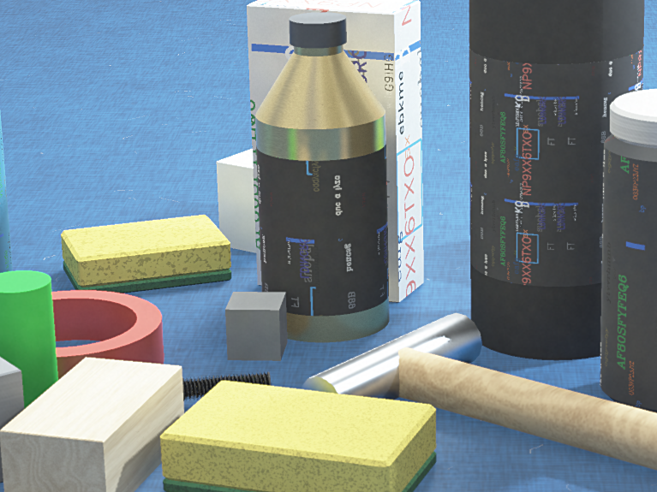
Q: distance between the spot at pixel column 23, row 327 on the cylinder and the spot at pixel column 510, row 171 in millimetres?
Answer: 257 mm.
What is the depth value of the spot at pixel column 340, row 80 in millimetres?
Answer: 1056 mm.
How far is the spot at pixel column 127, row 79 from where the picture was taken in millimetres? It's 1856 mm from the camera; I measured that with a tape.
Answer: 1856 mm.
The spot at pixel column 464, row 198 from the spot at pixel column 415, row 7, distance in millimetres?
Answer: 266 mm.
